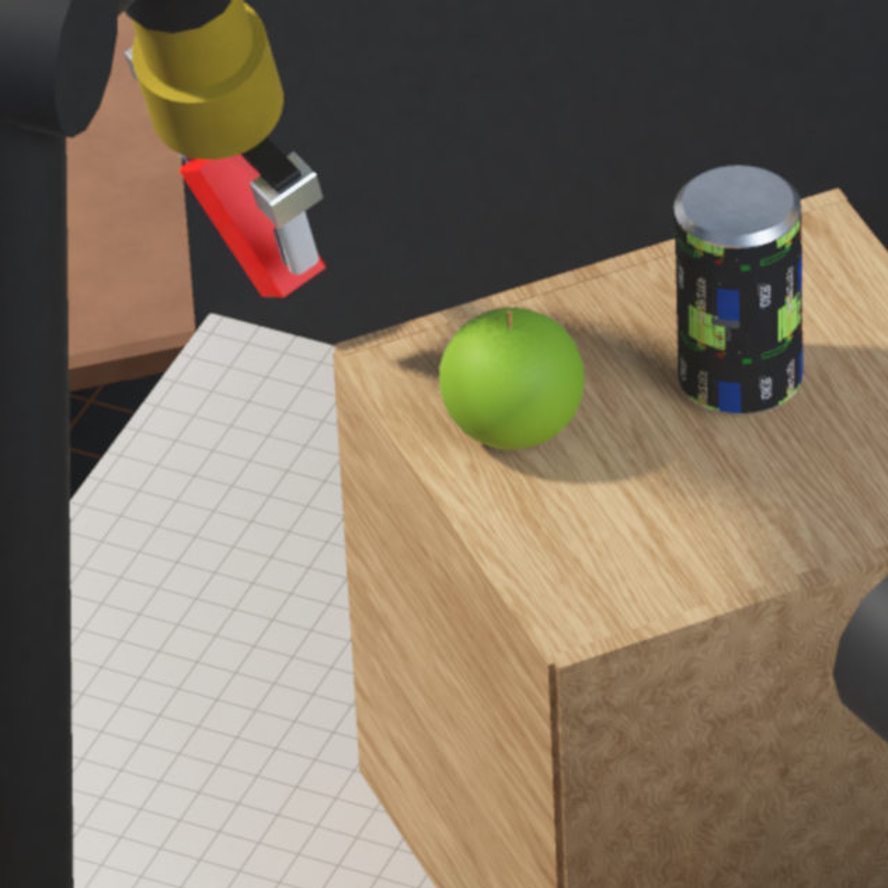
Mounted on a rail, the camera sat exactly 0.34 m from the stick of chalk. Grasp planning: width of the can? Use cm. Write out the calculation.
Depth: about 373.4 cm
Edges: (676, 291), (801, 291)
Apparent span = 801 - 676 = 125 px
Focal length: about 7180 px
Physical span = depth * apparent span / focal length = 373.4 * 125 / 7180 = 6.5 cm
